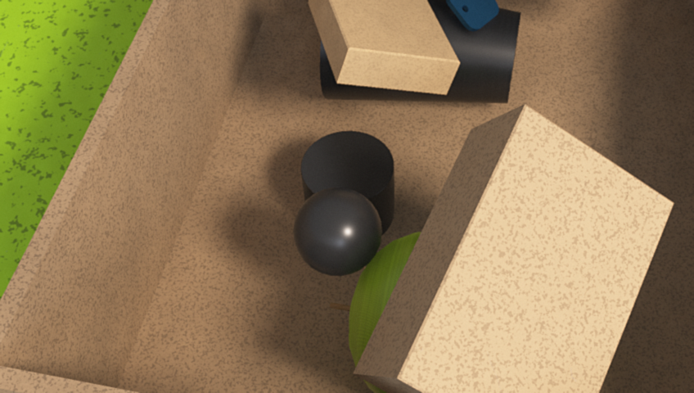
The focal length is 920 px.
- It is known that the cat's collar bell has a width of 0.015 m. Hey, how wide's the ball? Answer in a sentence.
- It's about 0.039 m across.
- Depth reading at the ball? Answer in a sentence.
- It's 0.394 m away.
